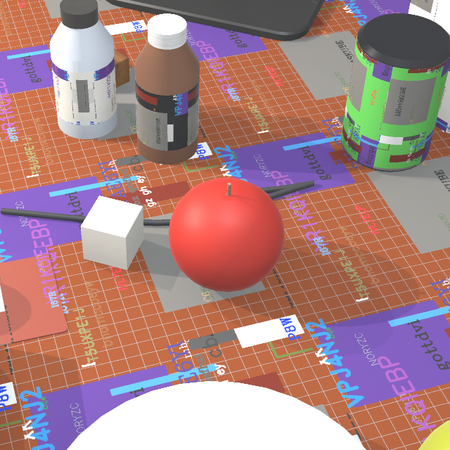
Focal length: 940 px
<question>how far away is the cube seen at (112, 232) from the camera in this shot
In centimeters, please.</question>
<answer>Somewhere near 68cm.</answer>
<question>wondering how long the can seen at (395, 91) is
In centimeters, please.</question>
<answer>13cm end to end.</answer>
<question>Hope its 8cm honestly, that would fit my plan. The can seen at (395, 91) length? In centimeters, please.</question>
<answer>About 13cm.</answer>
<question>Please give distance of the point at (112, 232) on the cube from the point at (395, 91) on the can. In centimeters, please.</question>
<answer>Estimated: 24cm.</answer>
